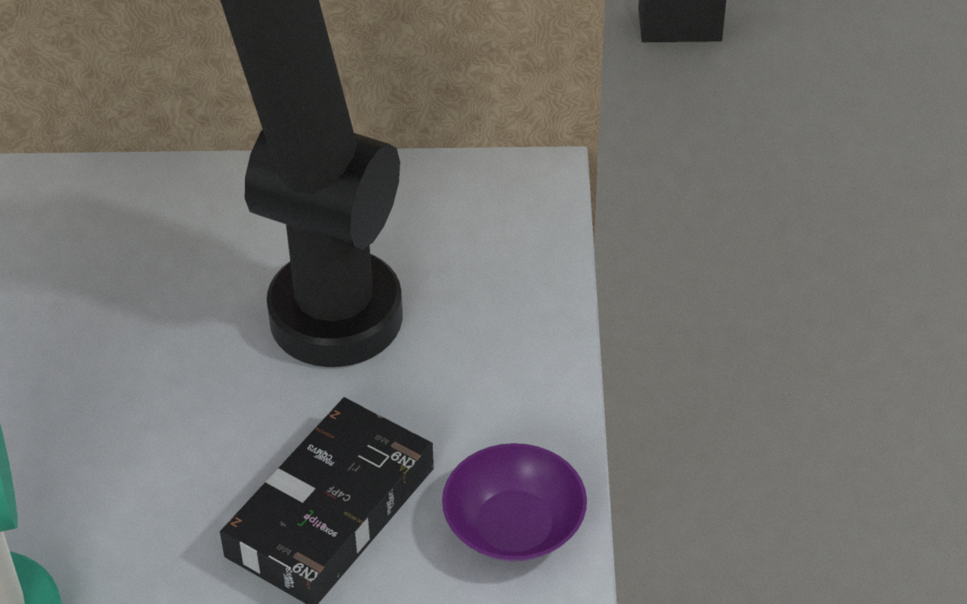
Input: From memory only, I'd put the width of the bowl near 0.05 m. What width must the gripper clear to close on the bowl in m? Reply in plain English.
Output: Around 0.11 m across.
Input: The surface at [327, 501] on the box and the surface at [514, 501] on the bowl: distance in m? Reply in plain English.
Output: Somewhere around 0.15 m.
